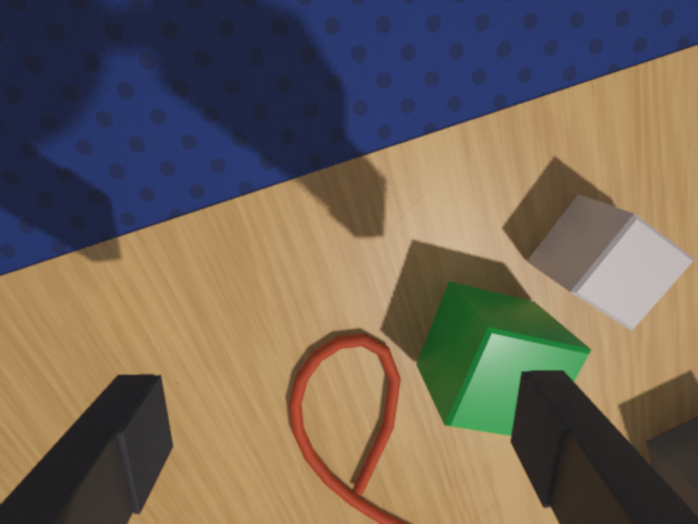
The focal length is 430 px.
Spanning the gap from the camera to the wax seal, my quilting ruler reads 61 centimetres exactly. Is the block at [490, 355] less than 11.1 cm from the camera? no
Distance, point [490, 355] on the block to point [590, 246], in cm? 5.5 cm
